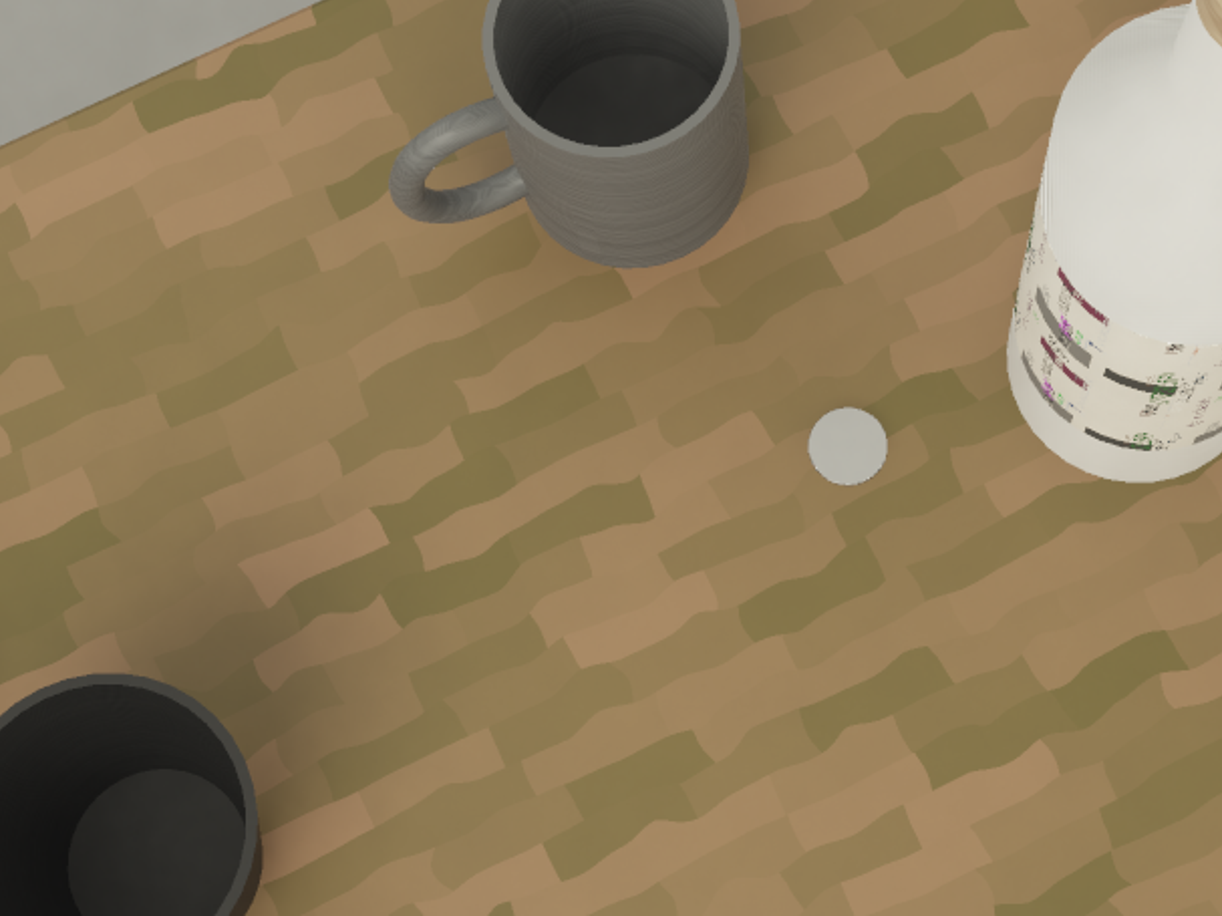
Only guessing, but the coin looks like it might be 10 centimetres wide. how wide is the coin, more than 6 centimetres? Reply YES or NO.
NO

